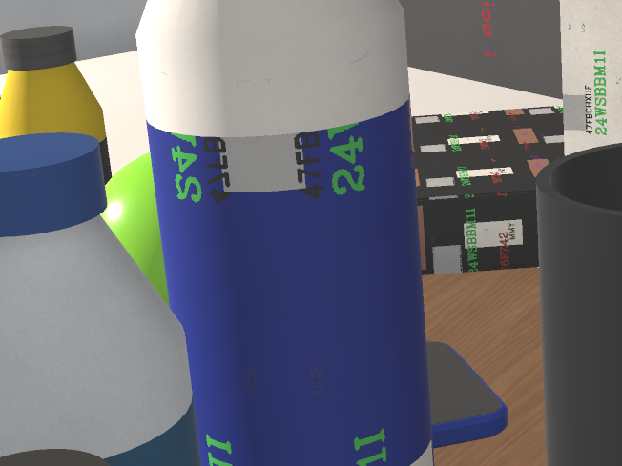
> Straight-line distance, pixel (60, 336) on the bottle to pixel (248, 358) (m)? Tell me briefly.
Around 0.083 m.
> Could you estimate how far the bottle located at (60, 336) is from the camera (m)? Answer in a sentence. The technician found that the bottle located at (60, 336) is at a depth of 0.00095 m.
It looks closer to 0.269 m, so I'd double-check that 0.00095 m.
